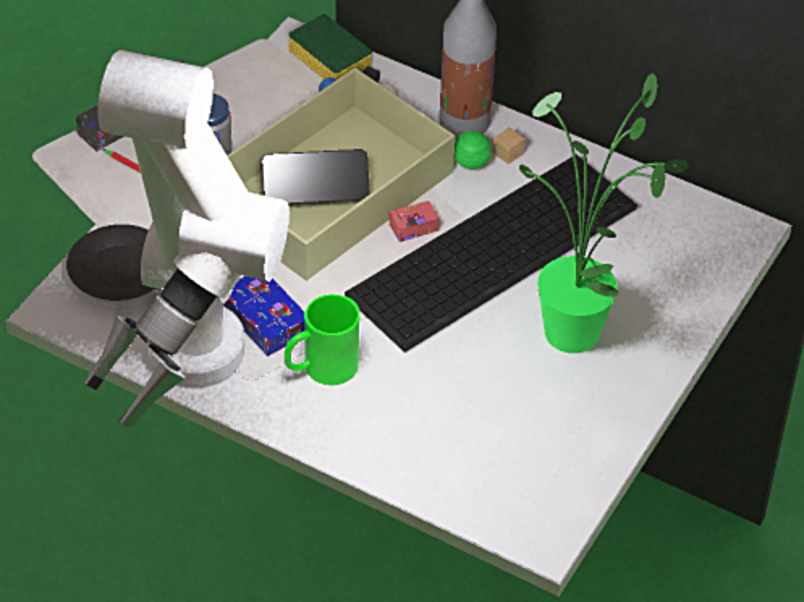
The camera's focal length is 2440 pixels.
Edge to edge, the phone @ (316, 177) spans 0.07 m.
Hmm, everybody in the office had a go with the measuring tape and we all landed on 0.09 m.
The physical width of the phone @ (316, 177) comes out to 0.09 m.
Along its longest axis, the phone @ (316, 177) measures 0.19 m.
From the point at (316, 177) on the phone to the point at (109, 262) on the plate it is 0.41 m.
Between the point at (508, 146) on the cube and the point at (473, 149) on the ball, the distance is 0.08 m.
